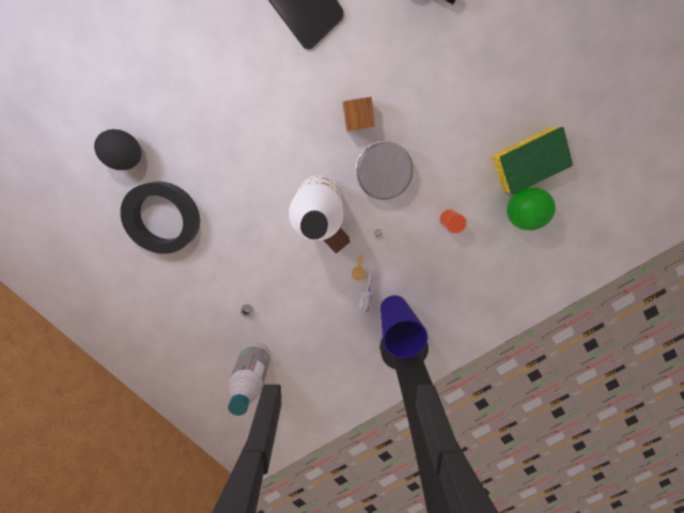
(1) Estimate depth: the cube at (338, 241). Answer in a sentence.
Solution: Its depth is about 53.3 centimetres.
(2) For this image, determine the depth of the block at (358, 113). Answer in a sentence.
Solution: The camera is 46.2 centimetres from the block at (358, 113).
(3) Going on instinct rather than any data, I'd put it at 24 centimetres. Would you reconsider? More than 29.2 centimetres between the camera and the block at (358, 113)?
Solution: Yep
